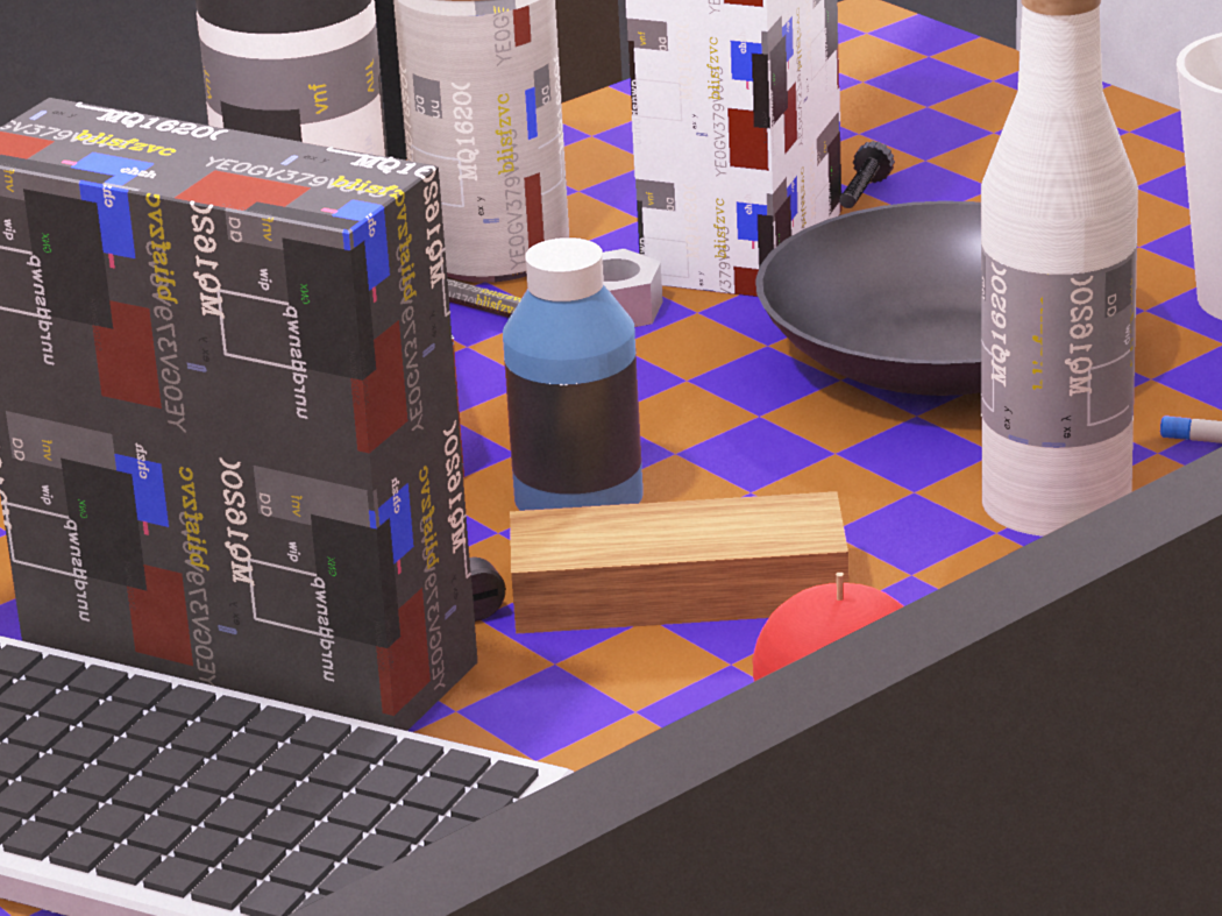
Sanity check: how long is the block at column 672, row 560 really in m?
0.13 m

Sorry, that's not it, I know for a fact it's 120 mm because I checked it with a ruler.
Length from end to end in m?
0.12 m

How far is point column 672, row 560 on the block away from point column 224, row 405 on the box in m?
0.18 m

